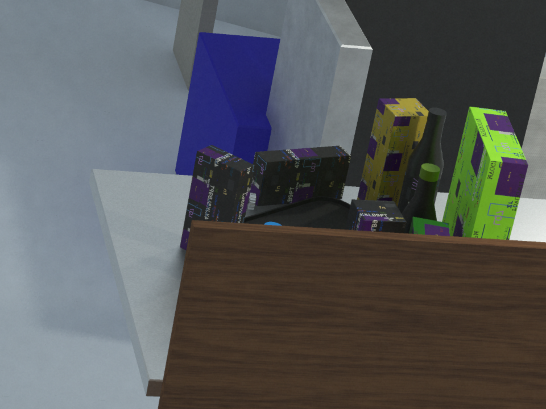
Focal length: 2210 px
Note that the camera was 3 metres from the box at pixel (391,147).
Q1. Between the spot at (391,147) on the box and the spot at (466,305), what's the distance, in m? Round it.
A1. Straight line: 0.6 metres.

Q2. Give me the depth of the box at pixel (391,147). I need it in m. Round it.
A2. It's 3 metres, as stated.

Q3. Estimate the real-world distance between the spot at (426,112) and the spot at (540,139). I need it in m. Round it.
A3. 1.5 metres

